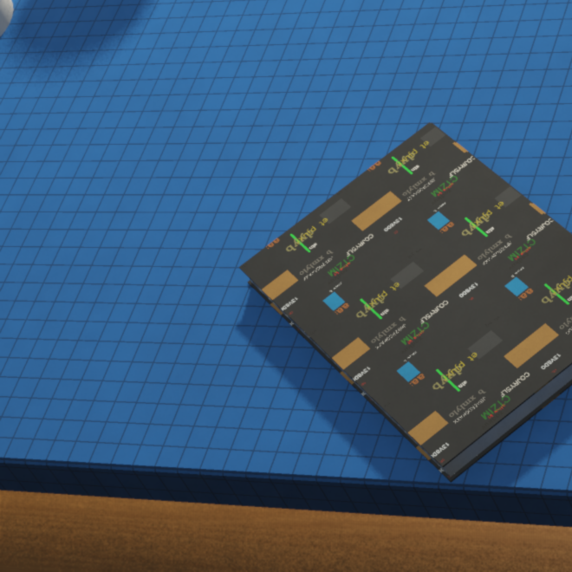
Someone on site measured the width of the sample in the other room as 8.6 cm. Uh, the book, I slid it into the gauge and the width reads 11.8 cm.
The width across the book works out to 11.8 cm.
